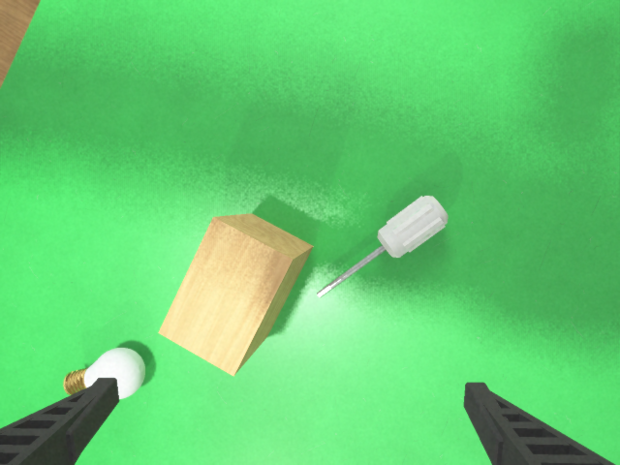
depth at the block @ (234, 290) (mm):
242
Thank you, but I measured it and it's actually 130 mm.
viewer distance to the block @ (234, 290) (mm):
130
